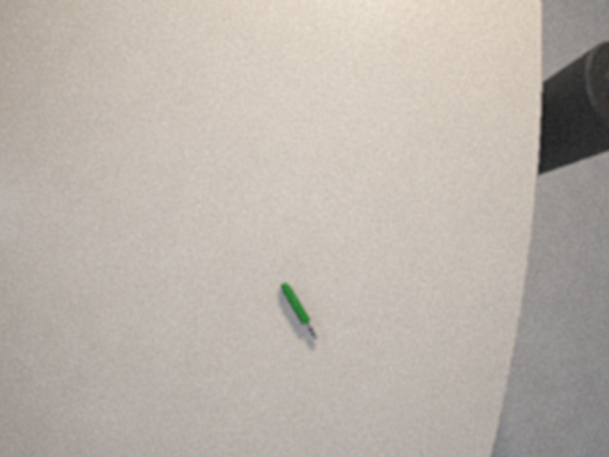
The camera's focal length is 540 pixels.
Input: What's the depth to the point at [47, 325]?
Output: approximately 368 mm
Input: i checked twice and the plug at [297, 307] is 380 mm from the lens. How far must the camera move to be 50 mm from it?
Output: 330 mm
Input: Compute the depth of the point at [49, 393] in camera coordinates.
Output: approximately 366 mm
